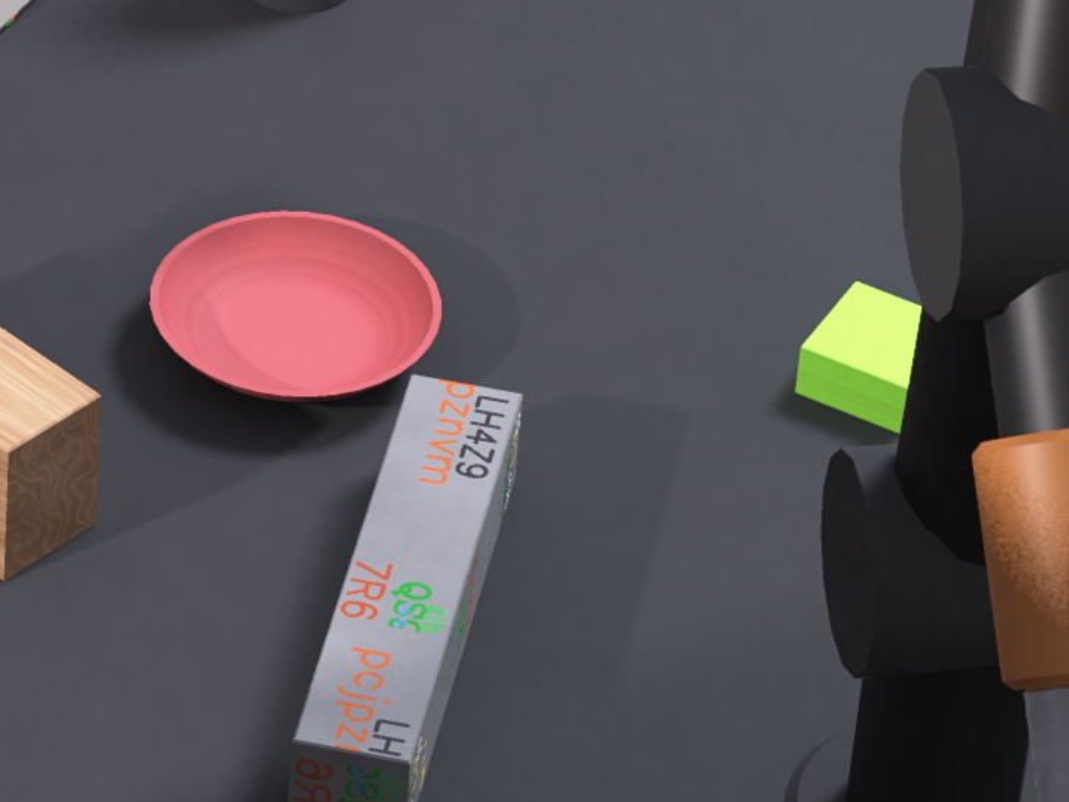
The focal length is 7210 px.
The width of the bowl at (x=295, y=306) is 0.1 meters.
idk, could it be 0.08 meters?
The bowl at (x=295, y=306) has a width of 0.1 meters.
